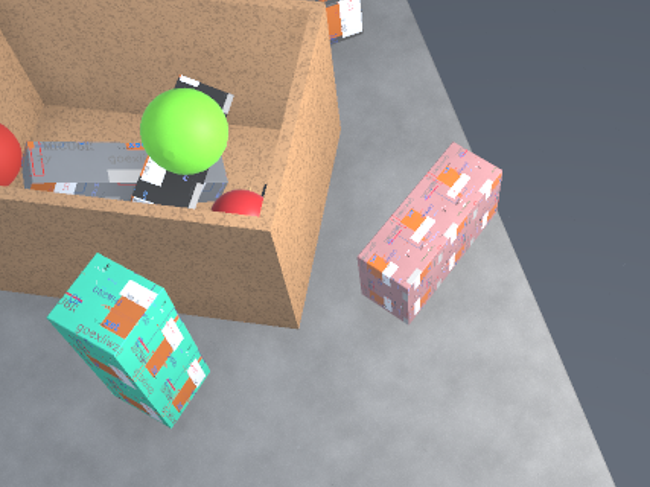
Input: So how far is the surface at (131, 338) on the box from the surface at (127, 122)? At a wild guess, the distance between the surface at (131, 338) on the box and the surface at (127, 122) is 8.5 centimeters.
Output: 42.3 centimeters
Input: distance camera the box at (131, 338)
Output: 80.4 centimeters
